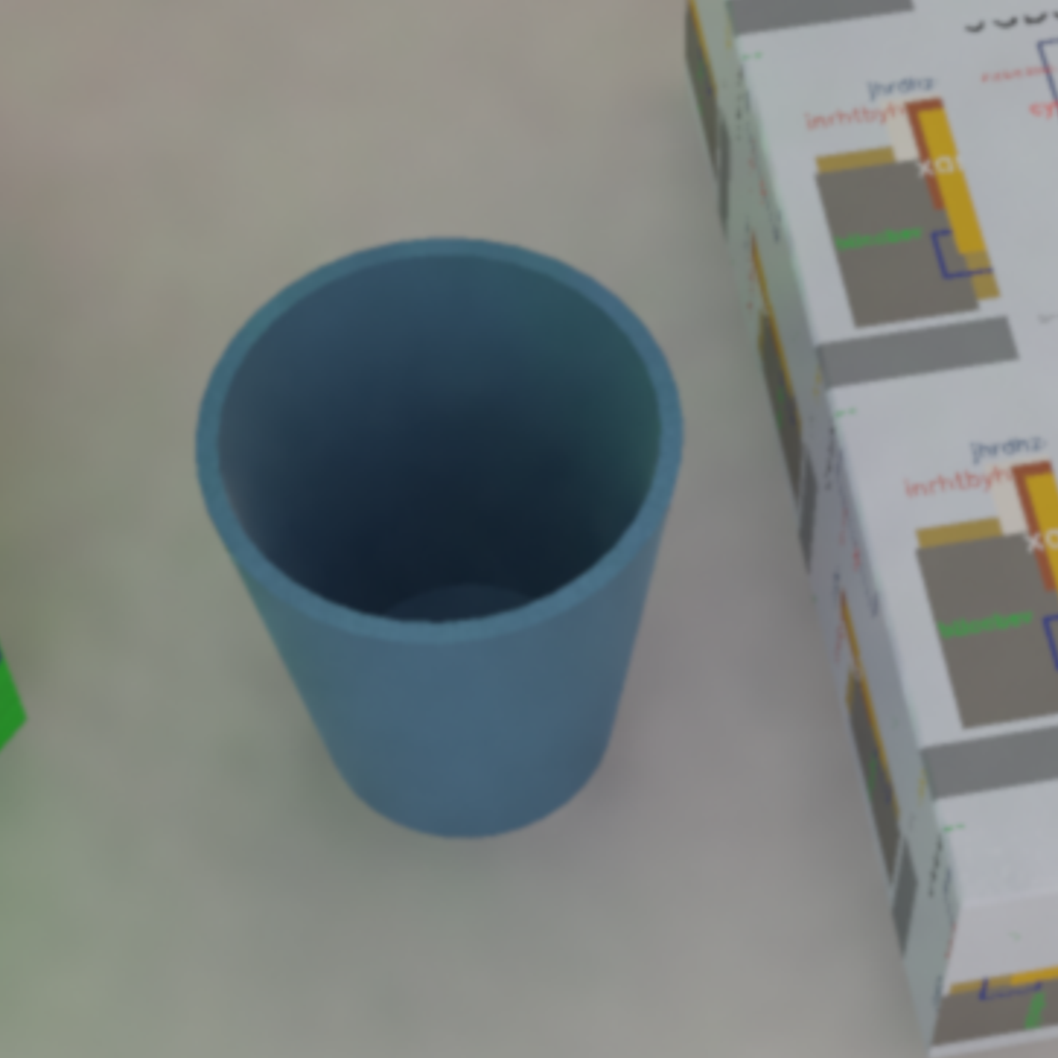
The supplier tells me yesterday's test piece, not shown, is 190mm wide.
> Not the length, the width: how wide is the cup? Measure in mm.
Approximately 62mm
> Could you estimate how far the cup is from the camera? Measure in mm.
Approximately 457mm
